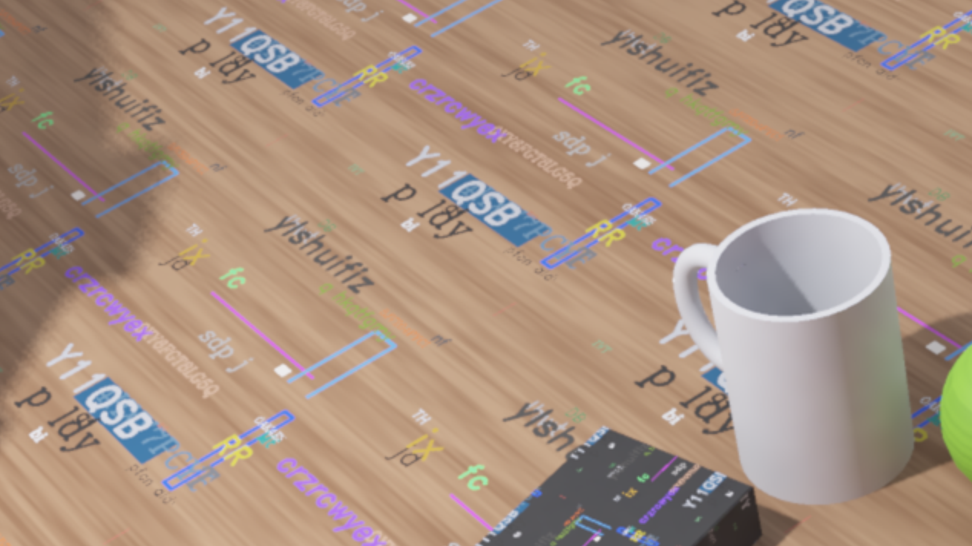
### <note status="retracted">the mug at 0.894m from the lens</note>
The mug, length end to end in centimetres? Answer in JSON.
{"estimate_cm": 11.6}

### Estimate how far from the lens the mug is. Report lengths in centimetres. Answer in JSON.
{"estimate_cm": 104.4}

